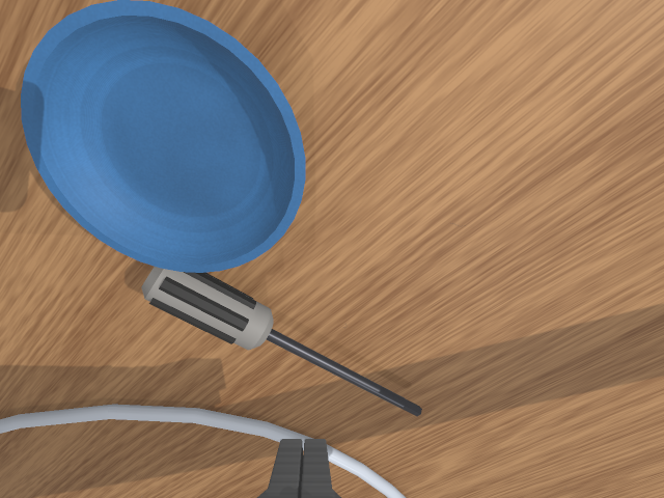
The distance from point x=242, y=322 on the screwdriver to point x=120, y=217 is 53 millimetres.
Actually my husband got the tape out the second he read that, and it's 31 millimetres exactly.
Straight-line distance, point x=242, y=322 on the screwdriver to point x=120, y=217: 31 millimetres.
